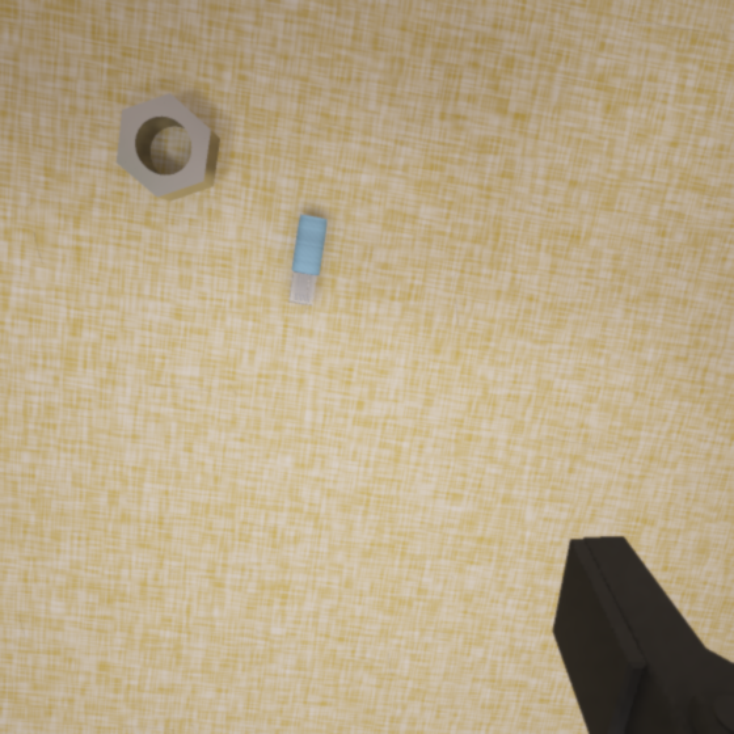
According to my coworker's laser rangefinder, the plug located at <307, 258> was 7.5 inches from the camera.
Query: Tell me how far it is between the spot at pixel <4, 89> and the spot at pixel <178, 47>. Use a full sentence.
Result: Going straight from the spot at pixel <4, 89> to the spot at pixel <178, 47> covers 2.3 inches.
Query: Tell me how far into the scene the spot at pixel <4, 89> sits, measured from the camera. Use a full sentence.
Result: The distance from the camera to the spot at pixel <4, 89> is 7.2 inches.
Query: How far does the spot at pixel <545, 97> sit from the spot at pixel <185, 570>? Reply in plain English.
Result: Straight-line distance, the spot at pixel <185, 570> to the spot at pixel <545, 97>: 8.8 inches.
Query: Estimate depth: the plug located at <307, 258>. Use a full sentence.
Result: Along the camera's viewing axis, the plug located at <307, 258> is 7.5 inches out.
